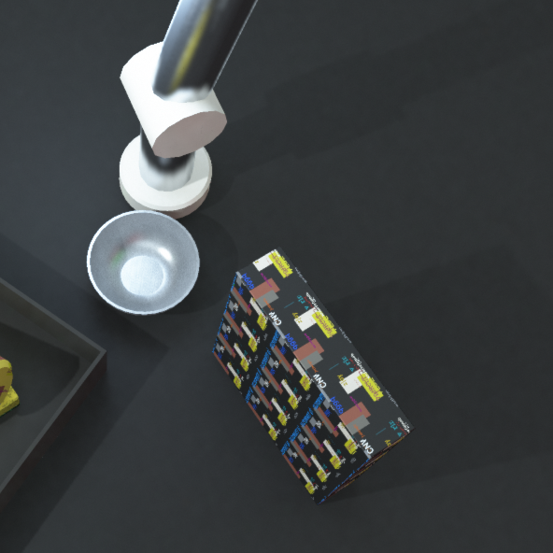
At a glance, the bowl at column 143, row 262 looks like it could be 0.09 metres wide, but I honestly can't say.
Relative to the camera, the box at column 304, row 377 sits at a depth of 0.974 metres.
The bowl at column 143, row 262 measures 0.13 metres across.
